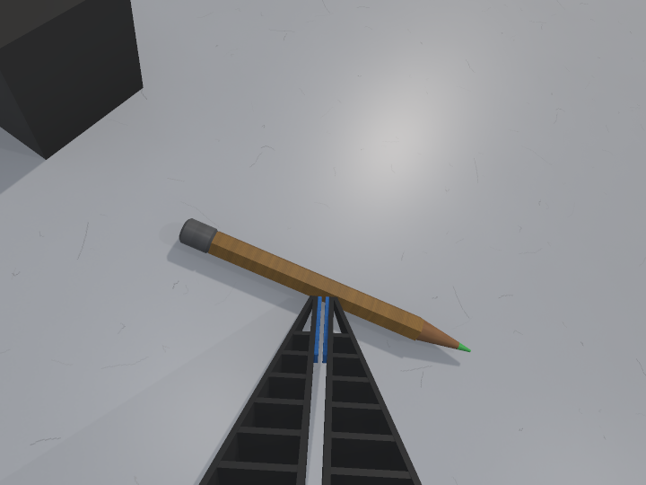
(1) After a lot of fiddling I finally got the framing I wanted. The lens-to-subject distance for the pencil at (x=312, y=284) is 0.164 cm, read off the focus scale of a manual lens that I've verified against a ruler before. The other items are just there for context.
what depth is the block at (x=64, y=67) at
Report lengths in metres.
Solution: 0.149 meters
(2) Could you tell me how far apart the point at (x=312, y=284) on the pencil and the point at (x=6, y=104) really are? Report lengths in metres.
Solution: 0.119 meters
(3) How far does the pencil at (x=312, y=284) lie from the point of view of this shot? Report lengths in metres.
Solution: 0.164 cm can't be right. It looks like about 0.164 meters.
